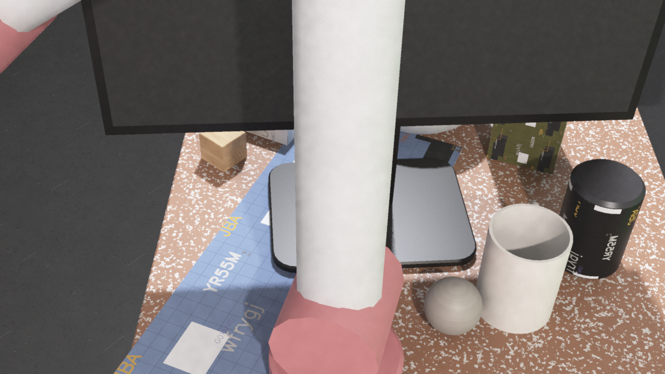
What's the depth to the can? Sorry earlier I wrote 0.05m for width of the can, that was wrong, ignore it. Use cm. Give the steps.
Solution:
Actual size ≈ 7.2 cm
Opposite edges: (562, 207), (632, 230)
Size in the image = √((632 − 562)² + (230 − 207)²) = 74 px
Focal length ≈ 870 px
Depth = focal length × actual size ÷ size in the image = 870 × 7.2 ÷ 74 = 84.6 cm
